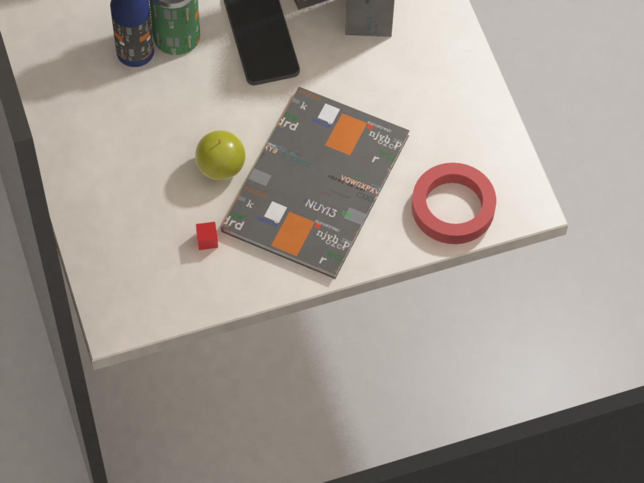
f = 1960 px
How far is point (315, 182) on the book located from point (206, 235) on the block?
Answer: 0.17 meters
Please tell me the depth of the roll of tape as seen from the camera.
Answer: 2.63 meters
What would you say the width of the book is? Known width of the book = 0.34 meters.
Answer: 0.34 meters
